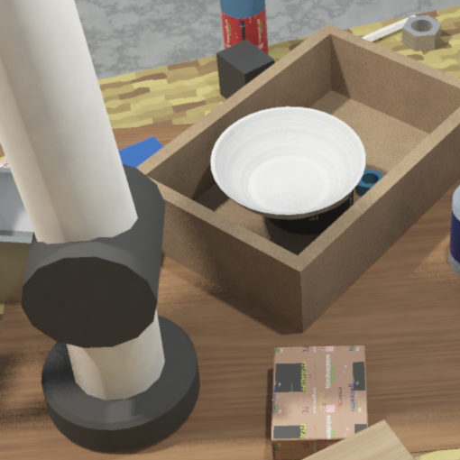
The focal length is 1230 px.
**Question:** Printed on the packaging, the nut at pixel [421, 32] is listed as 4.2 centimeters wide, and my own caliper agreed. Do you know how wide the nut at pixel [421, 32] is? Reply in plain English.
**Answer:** 4.2 centimeters wide.

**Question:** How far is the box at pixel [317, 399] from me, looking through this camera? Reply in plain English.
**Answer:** 96.9 centimeters from the camera.

